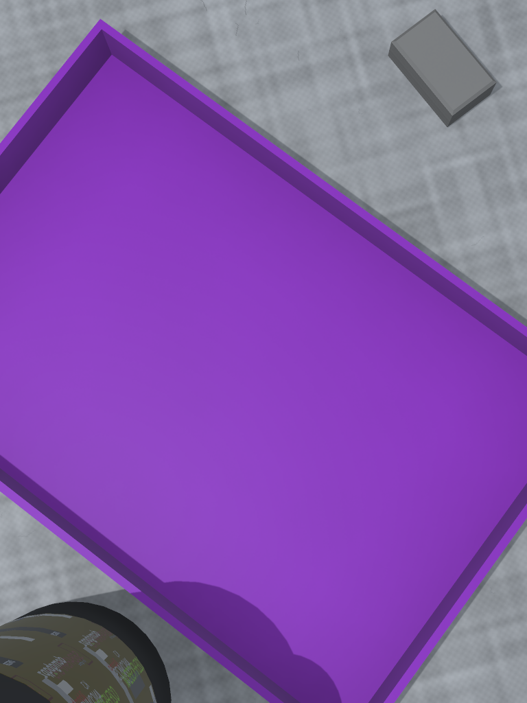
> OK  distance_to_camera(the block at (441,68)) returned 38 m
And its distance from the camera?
Roughly 0.418 m. The 38 m figure must have the wrong number or unit.
